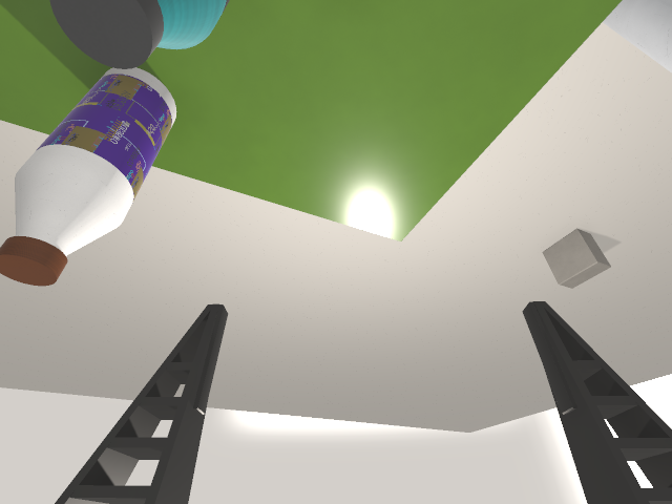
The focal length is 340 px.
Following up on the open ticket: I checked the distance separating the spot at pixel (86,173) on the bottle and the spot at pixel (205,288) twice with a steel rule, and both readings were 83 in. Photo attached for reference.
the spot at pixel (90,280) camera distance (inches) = 84
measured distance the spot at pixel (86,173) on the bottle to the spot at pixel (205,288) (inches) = 83
